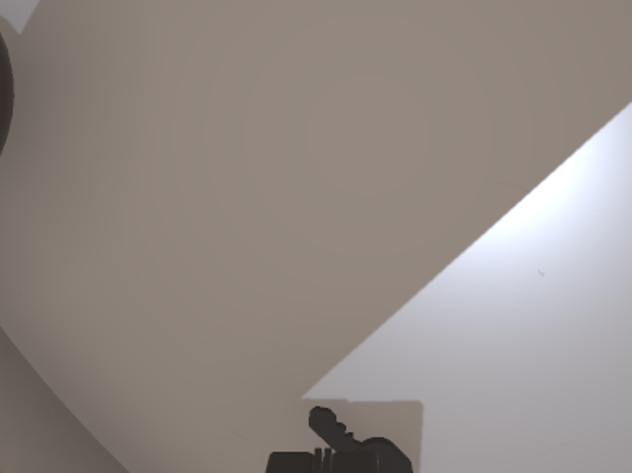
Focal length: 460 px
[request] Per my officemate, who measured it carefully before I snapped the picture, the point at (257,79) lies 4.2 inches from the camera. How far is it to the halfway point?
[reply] 2.1 inches
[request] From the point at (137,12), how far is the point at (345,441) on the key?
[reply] About 5.1 inches
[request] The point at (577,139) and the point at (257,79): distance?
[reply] About 3.1 inches
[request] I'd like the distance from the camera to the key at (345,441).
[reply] About 4.8 inches
